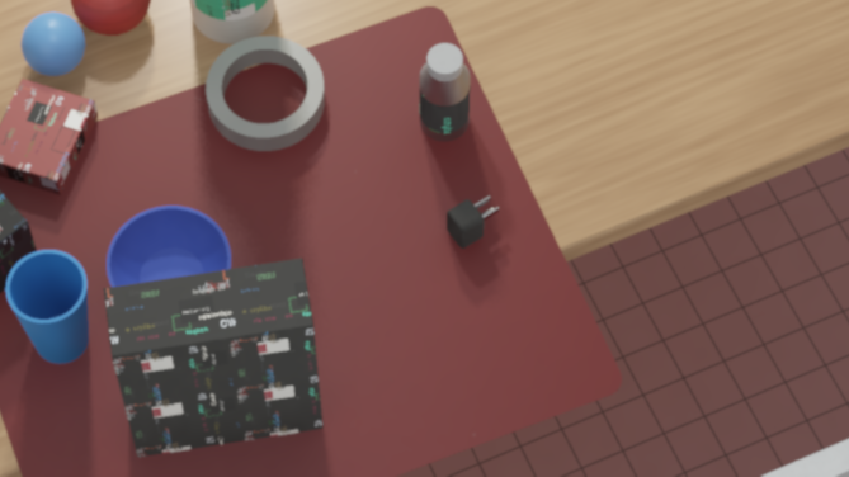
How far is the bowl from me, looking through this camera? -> 7.2 ft
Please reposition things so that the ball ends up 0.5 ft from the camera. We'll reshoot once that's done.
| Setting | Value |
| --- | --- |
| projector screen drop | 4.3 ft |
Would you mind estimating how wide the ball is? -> 0.2 ft
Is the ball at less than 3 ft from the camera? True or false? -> false
